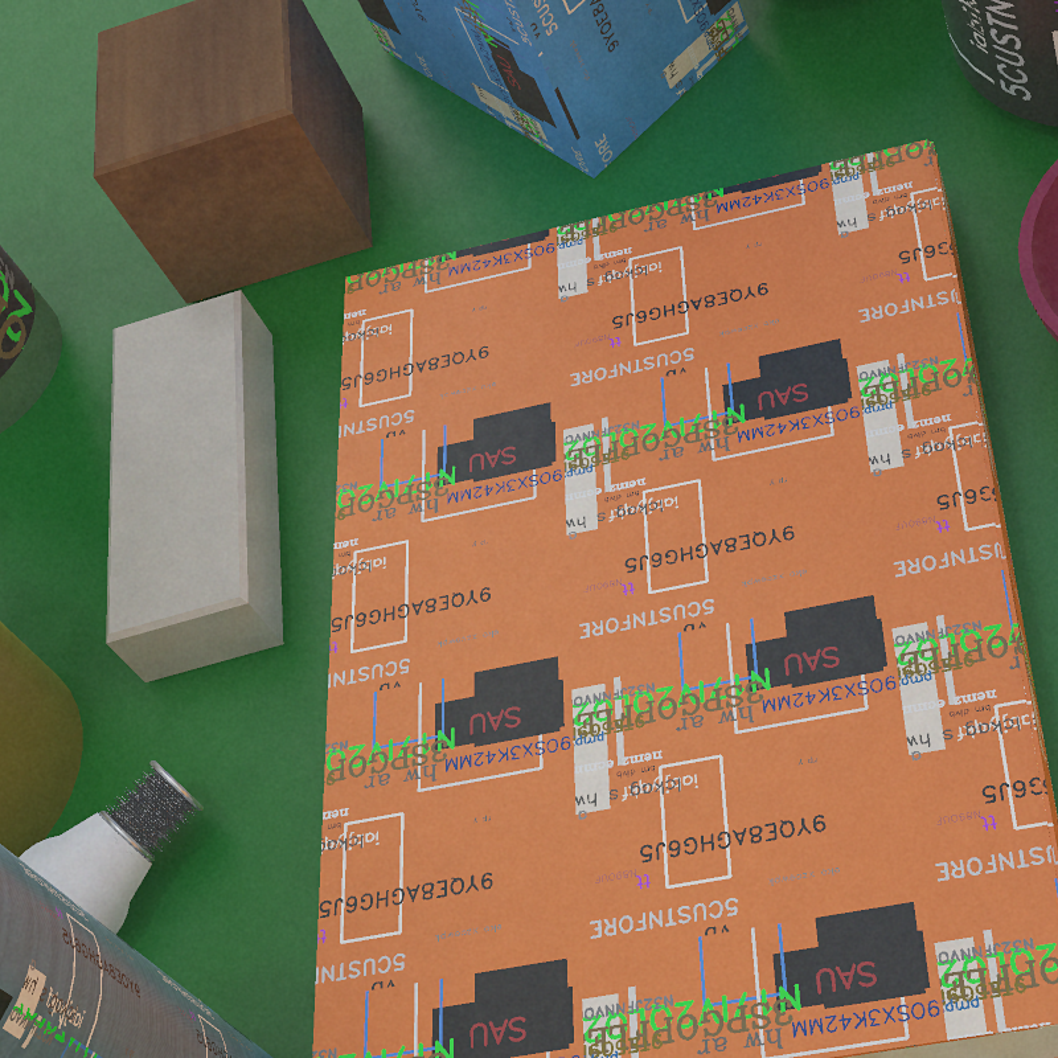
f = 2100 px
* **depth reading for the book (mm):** 450
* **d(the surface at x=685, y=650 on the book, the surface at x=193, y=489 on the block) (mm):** 142
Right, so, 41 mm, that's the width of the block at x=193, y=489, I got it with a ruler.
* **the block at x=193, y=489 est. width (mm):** 41
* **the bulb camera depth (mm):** 468
